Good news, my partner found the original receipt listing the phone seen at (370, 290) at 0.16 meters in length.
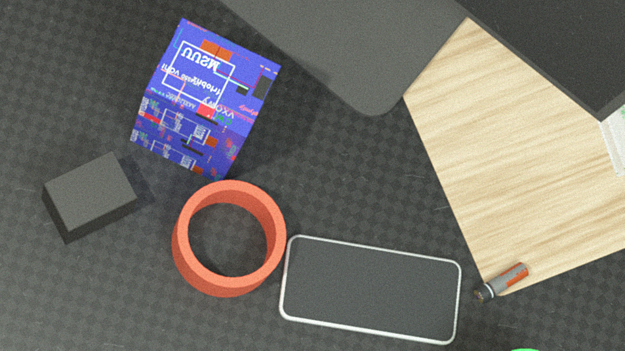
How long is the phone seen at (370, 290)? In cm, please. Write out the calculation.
Physical span: about 16.0 cm (as stated)
There's nothing to calculate: the length is 16.0 cm.
